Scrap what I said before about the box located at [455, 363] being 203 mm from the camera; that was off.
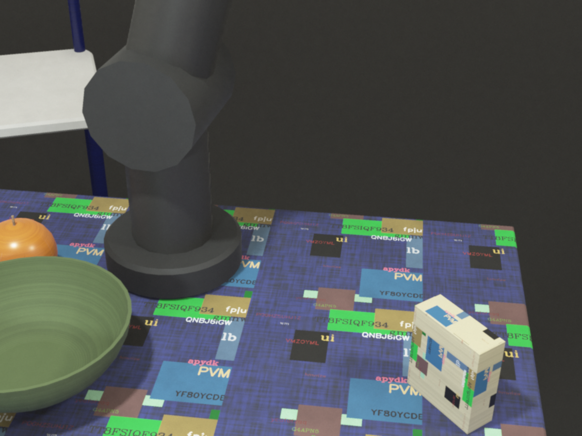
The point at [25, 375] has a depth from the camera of 747 mm.
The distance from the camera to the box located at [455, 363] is 683 mm.
